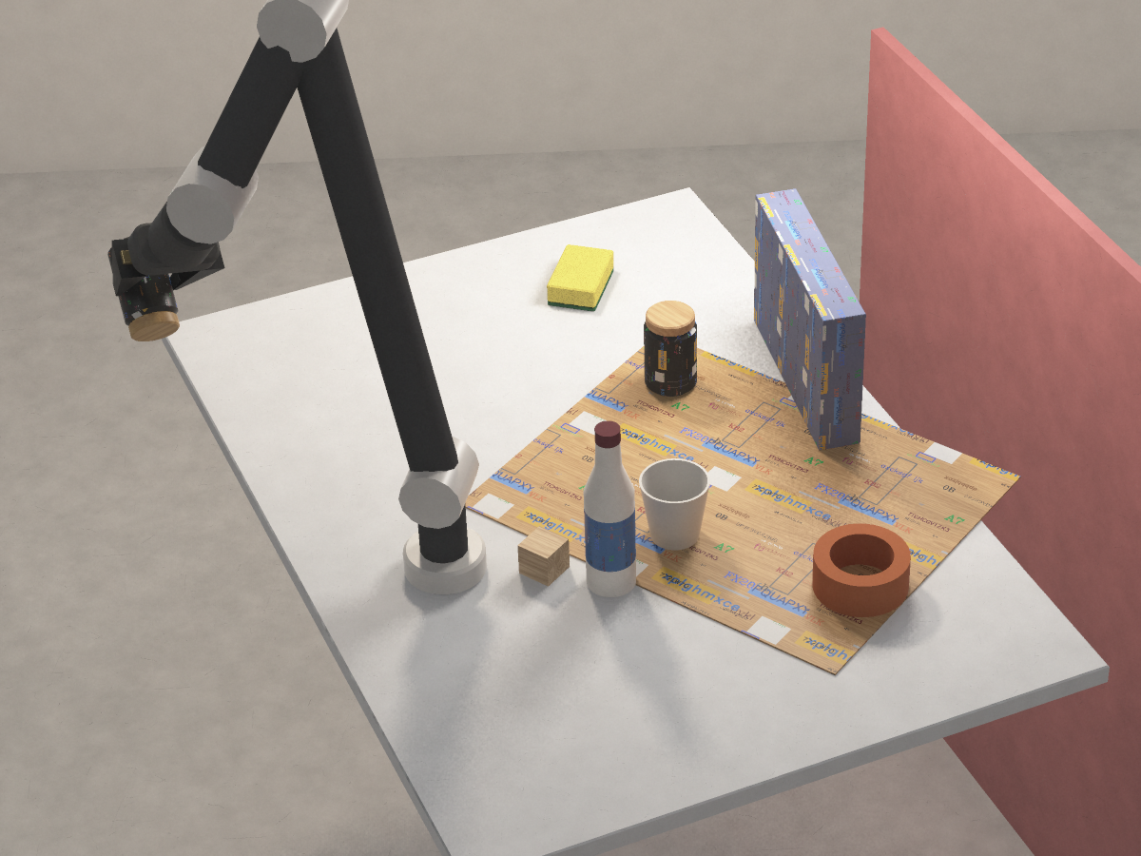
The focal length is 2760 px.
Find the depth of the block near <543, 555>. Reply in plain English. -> Somewhere near 328 centimeters.
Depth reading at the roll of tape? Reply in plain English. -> The camera is 322 centimeters from the roll of tape.
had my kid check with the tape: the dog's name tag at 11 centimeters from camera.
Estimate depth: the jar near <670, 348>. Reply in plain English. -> The jar near <670, 348> sits about 354 centimeters away.
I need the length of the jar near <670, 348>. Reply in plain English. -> It's 12 centimeters long.
